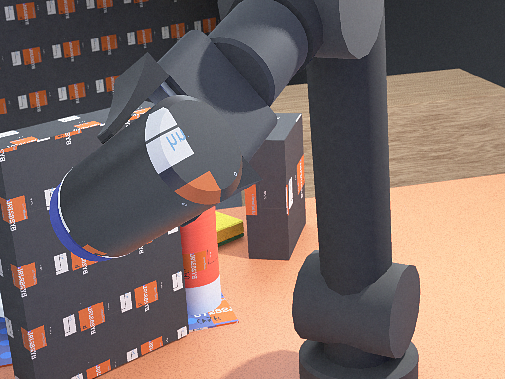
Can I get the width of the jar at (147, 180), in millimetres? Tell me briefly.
Maybe 68 millimetres.
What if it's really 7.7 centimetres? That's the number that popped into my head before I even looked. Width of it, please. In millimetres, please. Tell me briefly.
That'd be about 68 millimetres.
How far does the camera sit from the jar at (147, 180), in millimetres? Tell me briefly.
The jar at (147, 180) sits about 498 millimetres away.
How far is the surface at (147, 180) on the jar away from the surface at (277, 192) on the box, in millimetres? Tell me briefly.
Somewhere around 759 millimetres.
